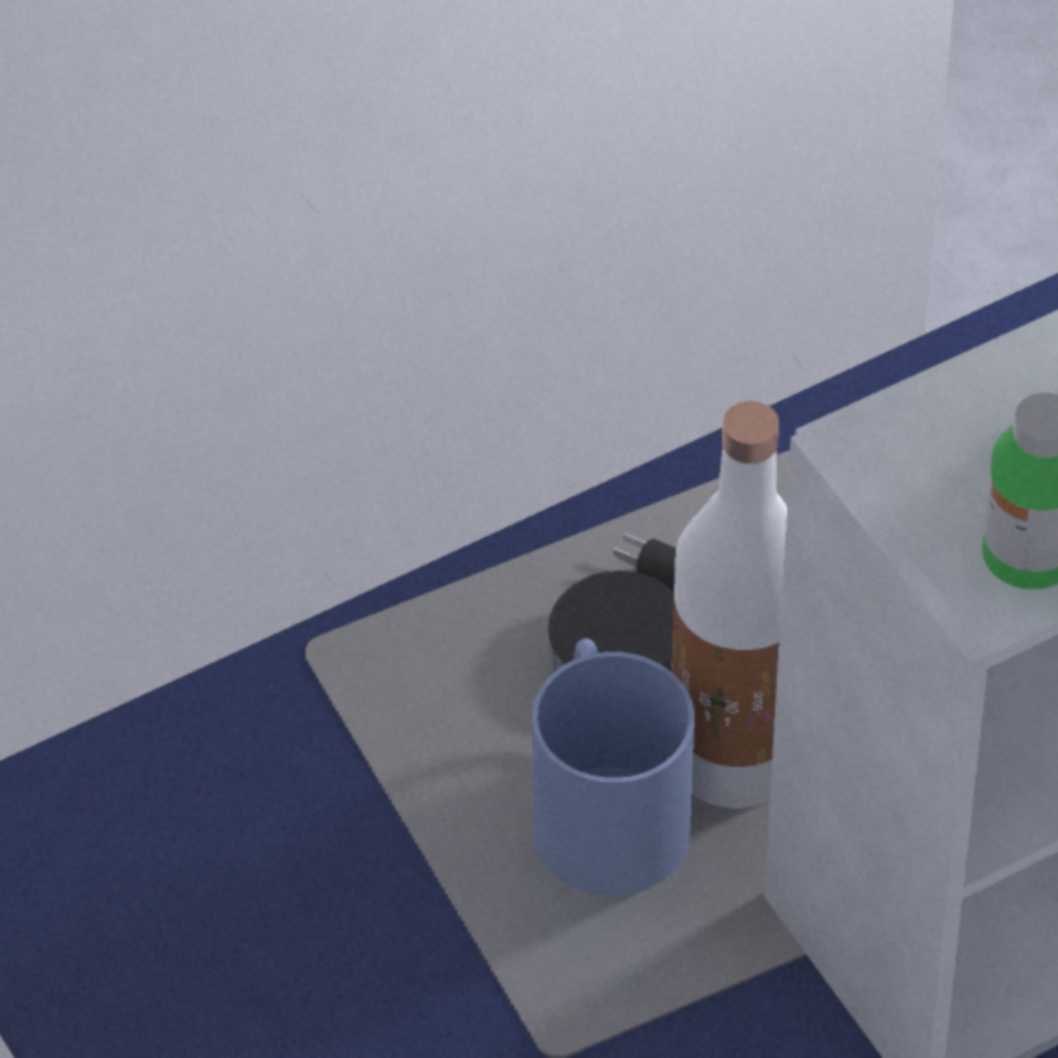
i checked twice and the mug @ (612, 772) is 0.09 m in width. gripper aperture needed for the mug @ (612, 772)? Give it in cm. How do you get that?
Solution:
True size ≈ 9.0 cm (your figure)
No estimate is needed, so the answer is 9.0 cm.
